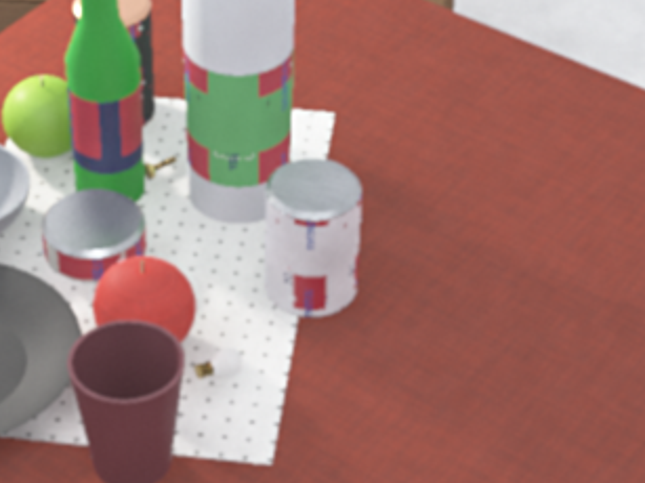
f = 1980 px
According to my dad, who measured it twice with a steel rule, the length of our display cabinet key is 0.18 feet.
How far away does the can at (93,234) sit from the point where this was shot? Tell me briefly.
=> It's 5.2 feet away.
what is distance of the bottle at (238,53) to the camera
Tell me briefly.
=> Estimated at 5.1 feet.
